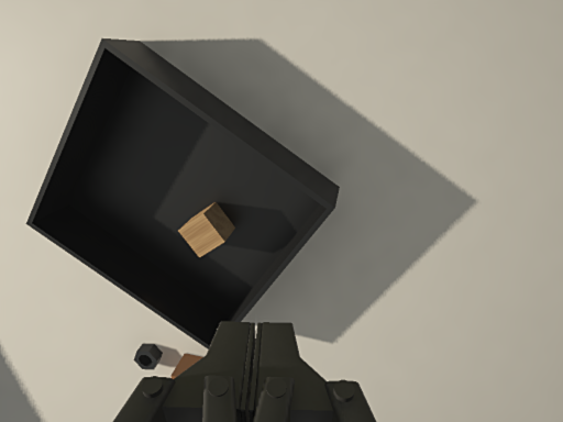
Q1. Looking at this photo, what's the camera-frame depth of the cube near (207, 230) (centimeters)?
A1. 34.5 cm

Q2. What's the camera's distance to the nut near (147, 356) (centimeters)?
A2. 46 cm

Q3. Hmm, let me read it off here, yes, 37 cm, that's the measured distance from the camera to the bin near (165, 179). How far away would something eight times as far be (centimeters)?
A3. 296 cm

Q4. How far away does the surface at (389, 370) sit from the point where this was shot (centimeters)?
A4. 40.1 cm

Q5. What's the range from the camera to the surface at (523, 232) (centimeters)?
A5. 32.5 cm

